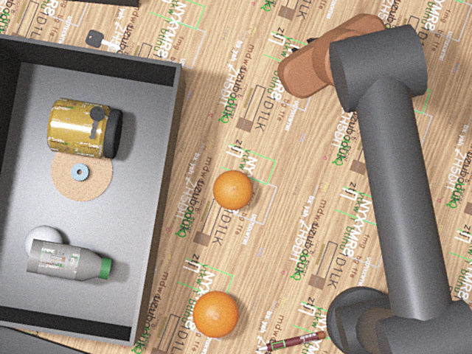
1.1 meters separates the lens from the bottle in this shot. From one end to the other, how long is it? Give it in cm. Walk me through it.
Depth = 110.0 cm (from the question)
Endpoints: (30, 255), (109, 269)
Span in the image = sqrt((109 - 30)**2 + (269 - 255)**2) = 80 px
Focal length ~ 860 px
Actual span = depth * span in the image / focal length = 110.0 * 80 / 860 = 10.2 cm
